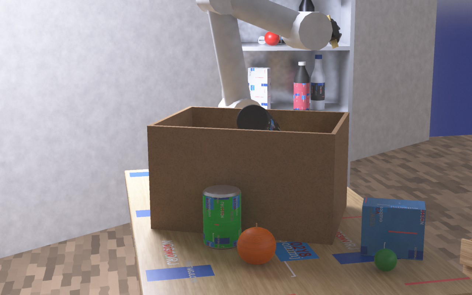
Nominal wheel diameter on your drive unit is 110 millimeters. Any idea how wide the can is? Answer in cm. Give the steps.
Distance: about 124.7 cm
Opposite edges: (203, 217), (240, 217)
Size in the image = 240 - 203 = 37 px
Focal length: about 650 px
Real size = distance * size in the image / focal length = 124.7 * 37 / 650 = 7.1 cm
